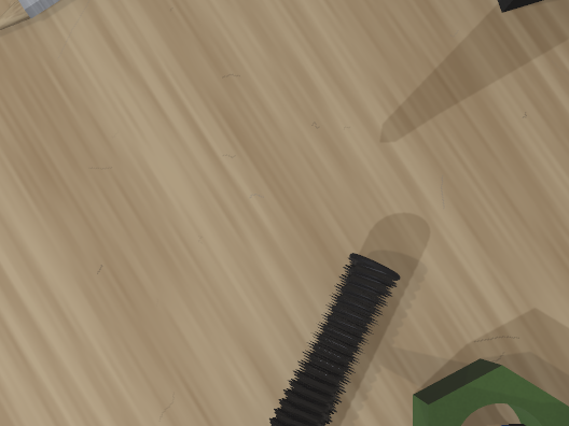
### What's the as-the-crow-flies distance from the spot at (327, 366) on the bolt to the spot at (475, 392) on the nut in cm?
4 cm.

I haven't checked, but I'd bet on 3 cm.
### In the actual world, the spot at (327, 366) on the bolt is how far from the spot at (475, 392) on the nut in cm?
4 cm.

